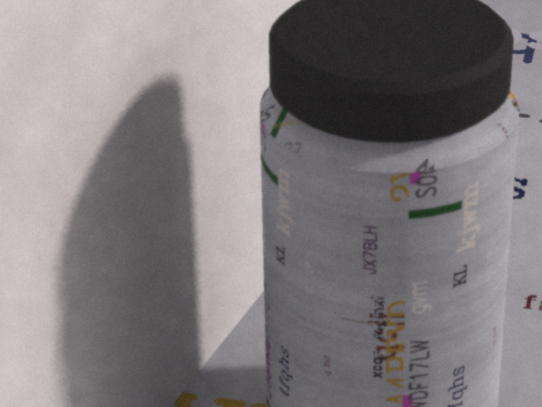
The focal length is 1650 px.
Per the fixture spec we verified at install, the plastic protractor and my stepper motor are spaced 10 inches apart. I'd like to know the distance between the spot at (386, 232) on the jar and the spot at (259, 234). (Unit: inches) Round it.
5

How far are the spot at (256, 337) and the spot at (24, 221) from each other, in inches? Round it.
5

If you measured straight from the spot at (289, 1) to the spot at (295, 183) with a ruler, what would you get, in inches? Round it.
4

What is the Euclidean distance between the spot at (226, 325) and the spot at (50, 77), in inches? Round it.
6

